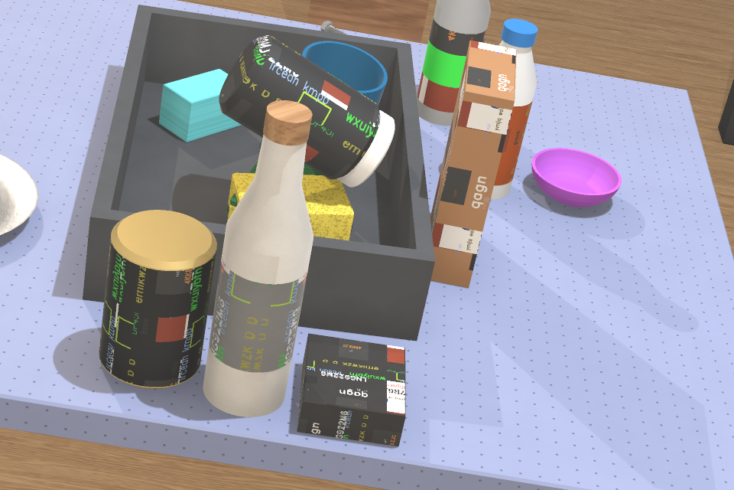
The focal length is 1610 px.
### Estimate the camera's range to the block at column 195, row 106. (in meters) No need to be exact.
1.4 m

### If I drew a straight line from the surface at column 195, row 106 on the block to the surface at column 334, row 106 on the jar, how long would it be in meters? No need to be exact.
0.2 m

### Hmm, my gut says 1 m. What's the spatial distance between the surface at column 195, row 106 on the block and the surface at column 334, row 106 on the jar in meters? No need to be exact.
0.2 m

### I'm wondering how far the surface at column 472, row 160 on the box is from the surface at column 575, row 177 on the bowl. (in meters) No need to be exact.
0.3 m

